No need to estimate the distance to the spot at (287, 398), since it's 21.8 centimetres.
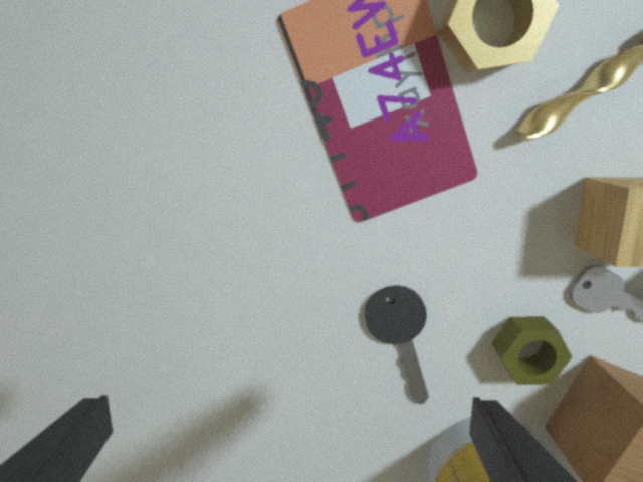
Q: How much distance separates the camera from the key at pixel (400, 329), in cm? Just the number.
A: 20.4
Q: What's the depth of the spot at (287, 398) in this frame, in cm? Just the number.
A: 21.8
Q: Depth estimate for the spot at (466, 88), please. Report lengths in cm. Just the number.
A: 17.9
